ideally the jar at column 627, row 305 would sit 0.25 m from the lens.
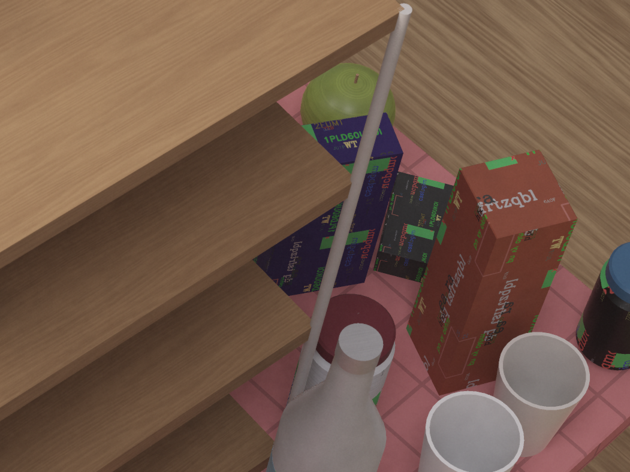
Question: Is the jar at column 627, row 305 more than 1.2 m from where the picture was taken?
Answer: Yep

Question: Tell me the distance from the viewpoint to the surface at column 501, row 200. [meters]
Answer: ~1.86 m

